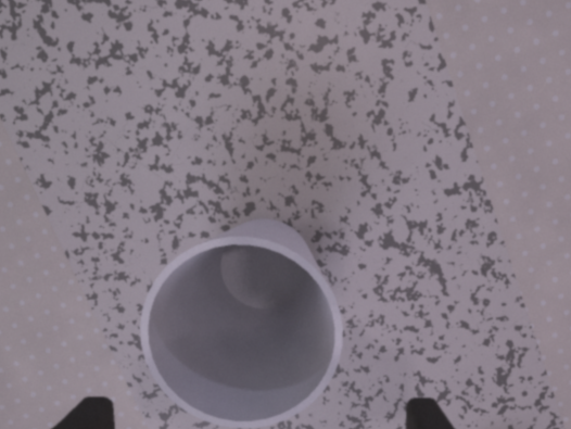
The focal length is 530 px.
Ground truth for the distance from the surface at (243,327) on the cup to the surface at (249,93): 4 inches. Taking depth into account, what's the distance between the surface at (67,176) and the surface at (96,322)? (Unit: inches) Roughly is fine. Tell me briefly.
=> 3 inches
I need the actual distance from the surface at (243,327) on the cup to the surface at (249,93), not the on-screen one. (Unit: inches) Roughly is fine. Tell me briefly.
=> 4 inches
